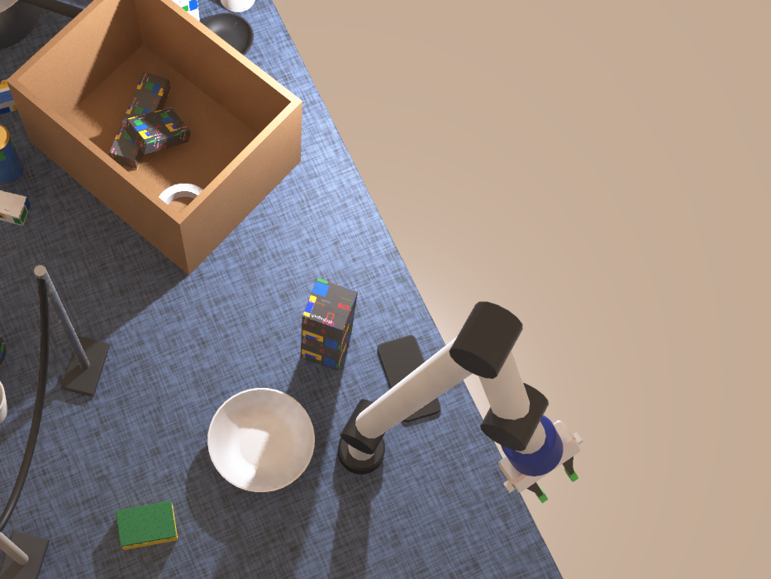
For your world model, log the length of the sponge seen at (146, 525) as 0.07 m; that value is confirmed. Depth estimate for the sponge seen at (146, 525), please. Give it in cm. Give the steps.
Physical span = 7.0 cm (given)
Edges: (118, 530), (174, 520)
Span in the image = √((174 − 118)² + (530 − 520)²) = 57 px
Focal length ≈ 1270 px
Depth = focal length × physical span ÷ span in the image = 1270 × 7.0 ÷ 57 = 156.0 cm
